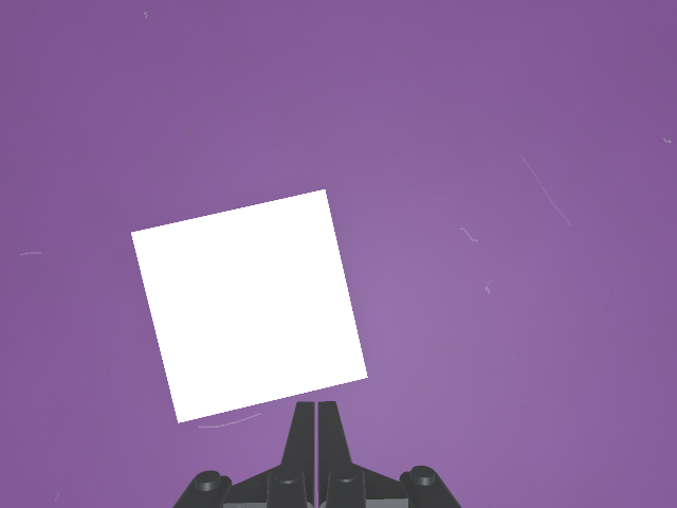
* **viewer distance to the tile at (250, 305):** 16.7 centimetres
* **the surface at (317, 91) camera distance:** 17 centimetres
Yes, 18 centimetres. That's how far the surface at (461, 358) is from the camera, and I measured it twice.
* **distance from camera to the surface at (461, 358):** 18 centimetres
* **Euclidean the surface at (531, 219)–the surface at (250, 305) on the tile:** 11.3 centimetres
